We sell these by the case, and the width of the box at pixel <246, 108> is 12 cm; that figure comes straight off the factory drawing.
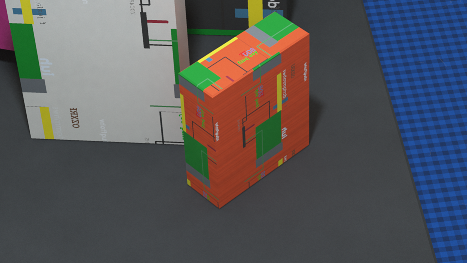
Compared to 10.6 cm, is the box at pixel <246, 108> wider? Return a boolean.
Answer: true
